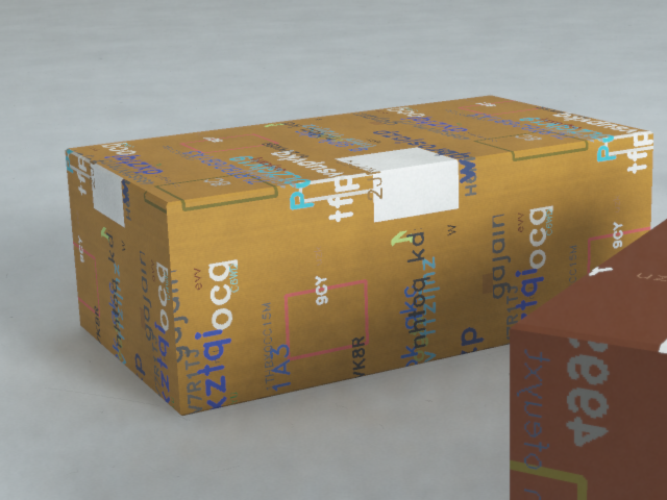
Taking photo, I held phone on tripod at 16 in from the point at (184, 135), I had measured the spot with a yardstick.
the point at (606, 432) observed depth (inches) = 7.1
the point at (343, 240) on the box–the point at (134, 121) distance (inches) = 16.4
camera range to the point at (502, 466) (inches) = 12.1
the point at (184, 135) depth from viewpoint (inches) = 16
